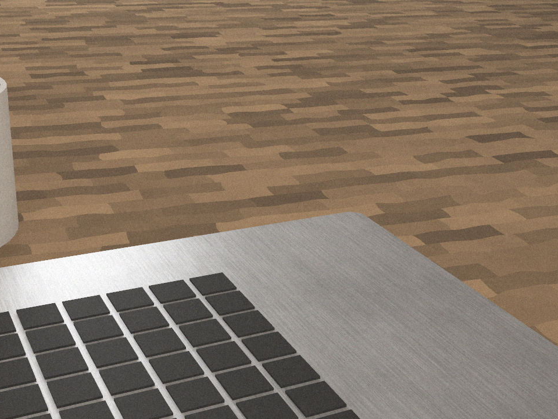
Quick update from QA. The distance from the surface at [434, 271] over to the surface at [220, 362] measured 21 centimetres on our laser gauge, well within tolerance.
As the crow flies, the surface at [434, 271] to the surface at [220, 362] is 21 centimetres.
